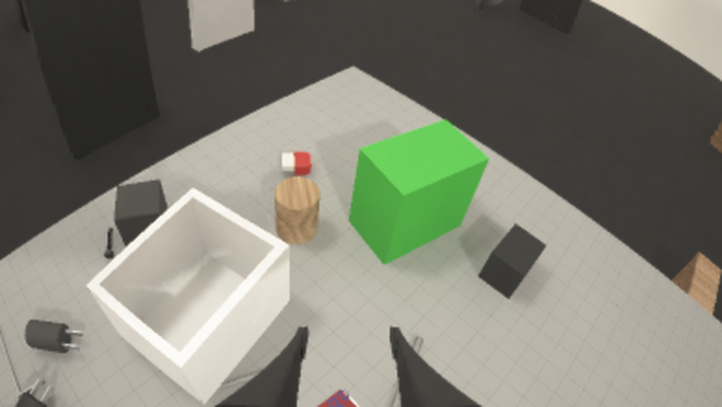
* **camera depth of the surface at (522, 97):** 2.12 m
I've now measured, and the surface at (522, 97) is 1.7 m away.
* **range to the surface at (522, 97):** 1.7 m
